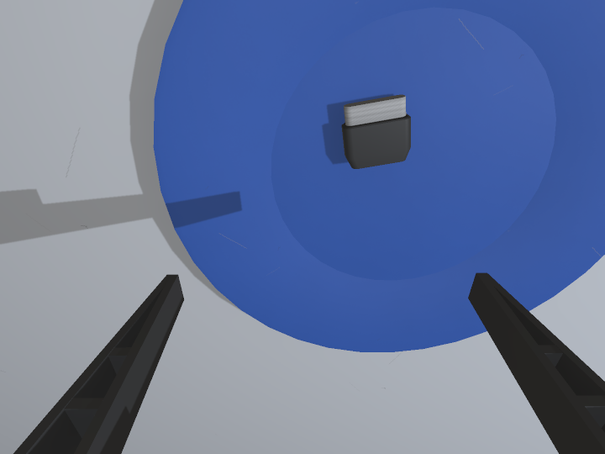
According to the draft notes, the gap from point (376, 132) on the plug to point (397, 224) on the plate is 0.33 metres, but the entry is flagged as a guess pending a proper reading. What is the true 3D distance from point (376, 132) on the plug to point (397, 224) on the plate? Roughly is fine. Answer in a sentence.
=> The straight-line distance between point (376, 132) on the plug and point (397, 224) on the plate is 0.06 metres.
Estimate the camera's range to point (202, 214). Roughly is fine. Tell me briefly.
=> In camera coordinates, point (202, 214) has a depth of 0.18 metres.
